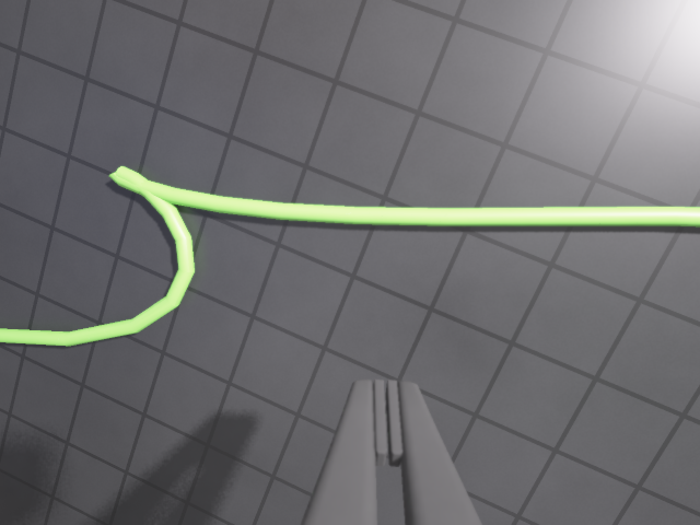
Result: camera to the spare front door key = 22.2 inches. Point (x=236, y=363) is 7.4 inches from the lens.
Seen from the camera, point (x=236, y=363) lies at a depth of 7.4 inches.
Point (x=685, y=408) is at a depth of 6.3 inches.
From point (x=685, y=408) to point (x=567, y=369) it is 1.7 inches.
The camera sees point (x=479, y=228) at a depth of 6.4 inches.
